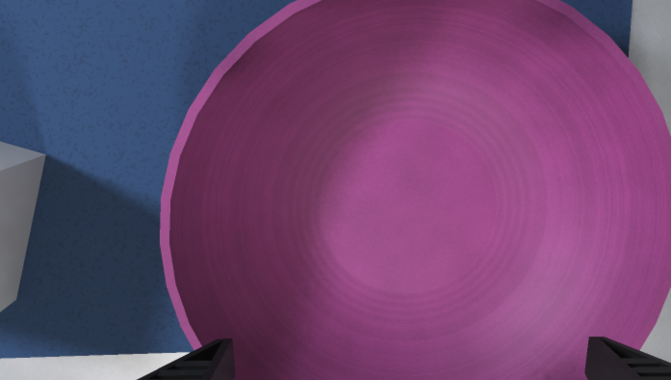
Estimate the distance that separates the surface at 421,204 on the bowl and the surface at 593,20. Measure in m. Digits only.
0.09
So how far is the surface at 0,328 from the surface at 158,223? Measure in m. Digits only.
0.08
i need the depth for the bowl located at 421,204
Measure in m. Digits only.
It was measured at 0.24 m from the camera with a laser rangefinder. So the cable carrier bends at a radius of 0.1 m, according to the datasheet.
0.24
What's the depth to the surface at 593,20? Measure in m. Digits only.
0.23
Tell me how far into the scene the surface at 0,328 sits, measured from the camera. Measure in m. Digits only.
0.26
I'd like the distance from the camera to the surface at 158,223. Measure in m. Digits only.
0.25
